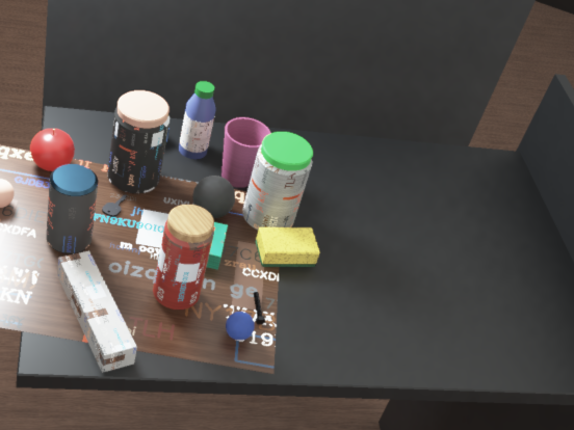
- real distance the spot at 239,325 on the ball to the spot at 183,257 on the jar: 0.125 meters.
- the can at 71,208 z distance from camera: 1.241 meters.
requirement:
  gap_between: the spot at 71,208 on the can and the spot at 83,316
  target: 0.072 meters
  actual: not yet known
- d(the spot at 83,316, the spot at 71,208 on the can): 0.154 meters.
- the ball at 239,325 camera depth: 1.234 meters.
